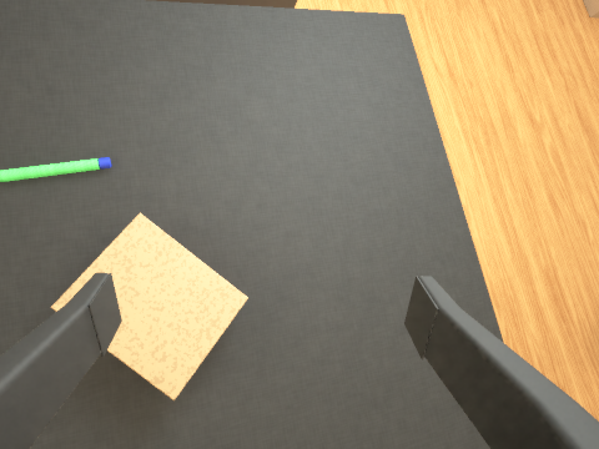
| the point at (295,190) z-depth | 15 in. |
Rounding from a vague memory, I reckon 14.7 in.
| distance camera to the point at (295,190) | 15 in. |
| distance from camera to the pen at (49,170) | 11.5 in. |
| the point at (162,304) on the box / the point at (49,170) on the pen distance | 6.3 in. |
